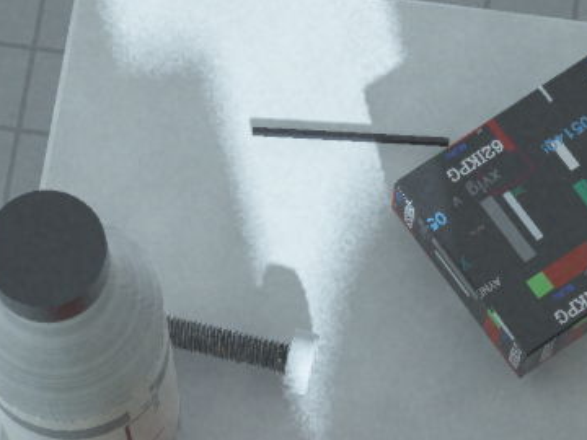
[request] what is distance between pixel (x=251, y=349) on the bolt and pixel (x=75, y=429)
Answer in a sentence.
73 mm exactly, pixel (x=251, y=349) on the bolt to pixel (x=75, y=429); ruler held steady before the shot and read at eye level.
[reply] Measured point to point, pixel (x=251, y=349) on the bolt and pixel (x=75, y=429) are 73 mm apart.
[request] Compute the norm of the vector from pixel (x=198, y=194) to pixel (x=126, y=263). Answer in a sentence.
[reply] Taking depth into account, pixel (x=198, y=194) and pixel (x=126, y=263) are 109 mm apart.
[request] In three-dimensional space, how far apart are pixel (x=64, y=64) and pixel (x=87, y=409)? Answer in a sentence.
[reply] The distance from pixel (x=64, y=64) to pixel (x=87, y=409) is 132 mm.
